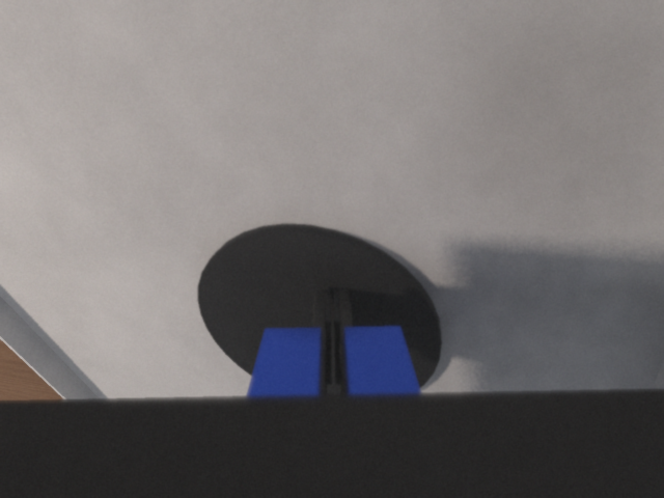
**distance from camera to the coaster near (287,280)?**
11.3 cm

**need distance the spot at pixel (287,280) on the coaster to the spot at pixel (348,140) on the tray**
4.8 cm

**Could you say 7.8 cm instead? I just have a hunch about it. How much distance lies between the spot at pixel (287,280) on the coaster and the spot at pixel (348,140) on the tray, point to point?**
4.8 cm

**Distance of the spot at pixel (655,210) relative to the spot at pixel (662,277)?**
2 cm

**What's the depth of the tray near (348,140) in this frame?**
8.6 cm

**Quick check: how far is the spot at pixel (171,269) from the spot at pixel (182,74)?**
6.9 cm

